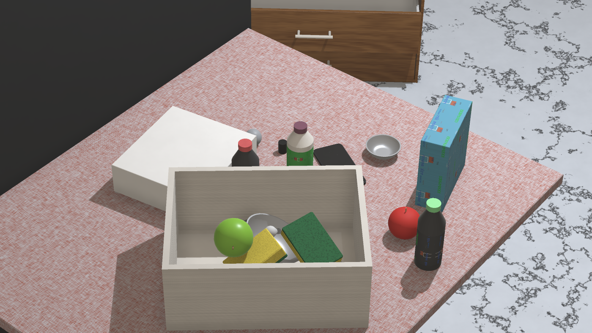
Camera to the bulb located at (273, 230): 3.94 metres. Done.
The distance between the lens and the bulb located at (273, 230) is 3.94 metres.
